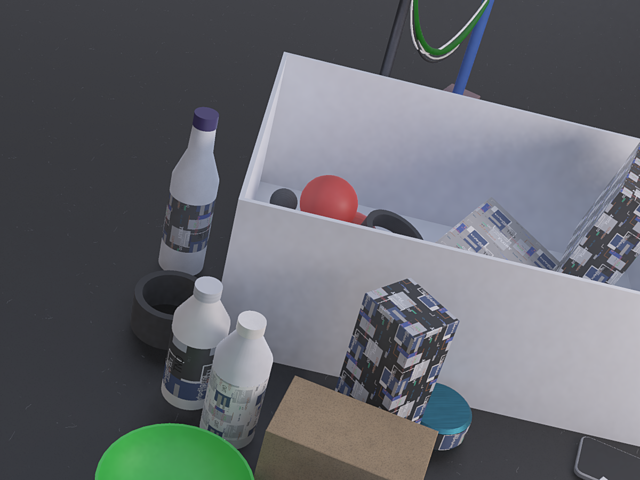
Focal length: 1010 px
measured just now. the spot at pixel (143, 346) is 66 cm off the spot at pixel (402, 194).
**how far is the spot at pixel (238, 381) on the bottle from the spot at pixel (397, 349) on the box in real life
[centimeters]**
~21.5 cm.

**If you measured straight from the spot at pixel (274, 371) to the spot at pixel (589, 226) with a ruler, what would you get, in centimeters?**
~56.6 cm.

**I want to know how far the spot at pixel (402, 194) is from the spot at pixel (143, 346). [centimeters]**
66 cm.

